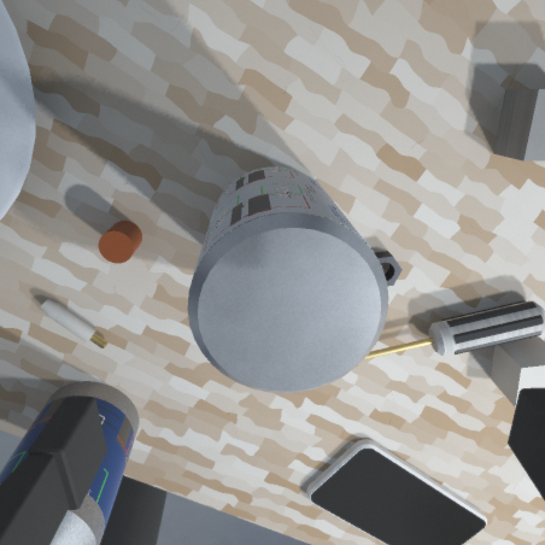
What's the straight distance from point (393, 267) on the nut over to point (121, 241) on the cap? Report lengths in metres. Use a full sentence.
The 3D distance between point (393, 267) on the nut and point (121, 241) on the cap comes to 0.157 m.
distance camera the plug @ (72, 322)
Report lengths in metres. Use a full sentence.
The camera sees the plug @ (72, 322) at a depth of 0.263 m.
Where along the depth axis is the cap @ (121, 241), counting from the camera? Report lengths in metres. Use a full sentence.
Relative to the camera, the cap @ (121, 241) sits at a depth of 0.233 m.
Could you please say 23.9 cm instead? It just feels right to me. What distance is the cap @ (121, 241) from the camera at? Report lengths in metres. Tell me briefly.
The cap @ (121, 241) sits 0.233 m from the camera.
